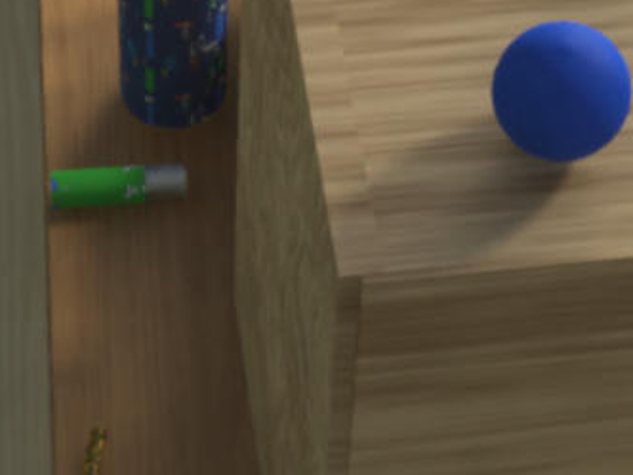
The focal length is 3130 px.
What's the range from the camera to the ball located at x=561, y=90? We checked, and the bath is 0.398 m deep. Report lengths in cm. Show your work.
True span ≈ 4.8 cm
Endpoints: (512, 42), (610, 140)
Apparent span = sqrt((610 - 512)^2 + (140 - 42)^2) = 139 px
Depth = focal length * true span / apparent span = 3130 * 4.8 / 139 = 108.1 cm
